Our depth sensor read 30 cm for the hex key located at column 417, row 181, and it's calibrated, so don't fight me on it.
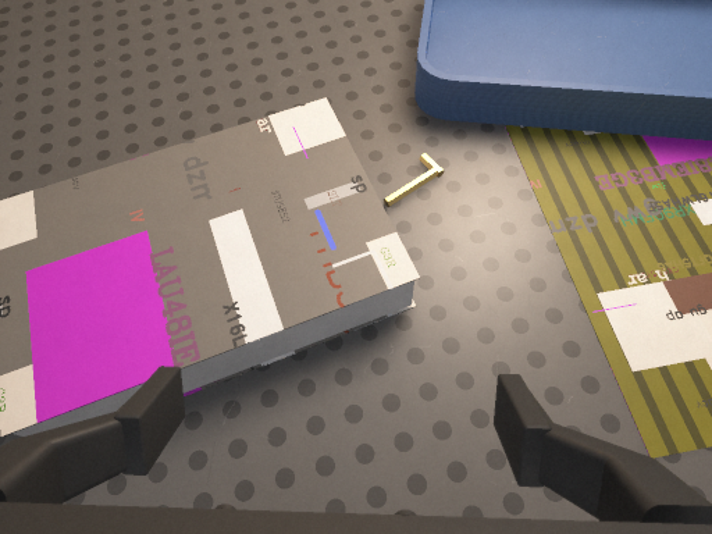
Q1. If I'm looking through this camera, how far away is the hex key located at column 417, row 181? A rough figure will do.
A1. 30 cm

